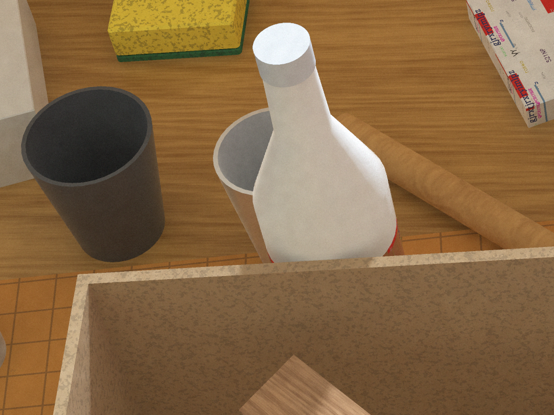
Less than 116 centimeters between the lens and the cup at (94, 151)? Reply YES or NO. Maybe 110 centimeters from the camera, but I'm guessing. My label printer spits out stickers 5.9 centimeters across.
NO

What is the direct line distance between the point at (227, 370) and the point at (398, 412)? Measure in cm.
around 10.7 centimeters

